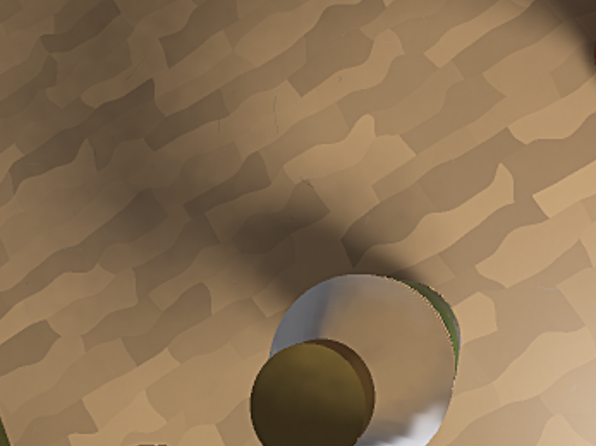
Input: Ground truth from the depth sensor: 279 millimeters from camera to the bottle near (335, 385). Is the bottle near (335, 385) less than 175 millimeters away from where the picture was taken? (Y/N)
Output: N
